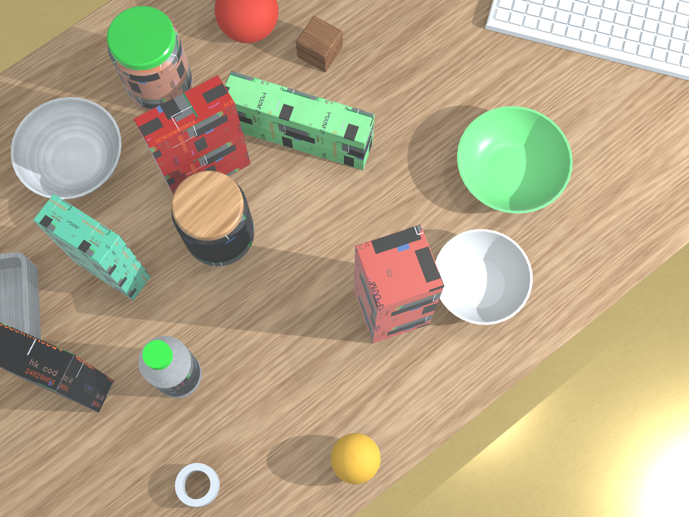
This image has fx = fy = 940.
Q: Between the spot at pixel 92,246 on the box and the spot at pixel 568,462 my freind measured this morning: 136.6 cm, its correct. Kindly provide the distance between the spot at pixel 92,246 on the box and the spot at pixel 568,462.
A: 136.6 cm.
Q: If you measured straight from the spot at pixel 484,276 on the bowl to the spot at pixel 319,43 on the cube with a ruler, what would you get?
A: About 42 cm.
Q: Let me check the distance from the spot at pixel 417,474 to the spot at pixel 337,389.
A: About 90.6 cm.
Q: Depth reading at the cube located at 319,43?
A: About 139.3 cm.
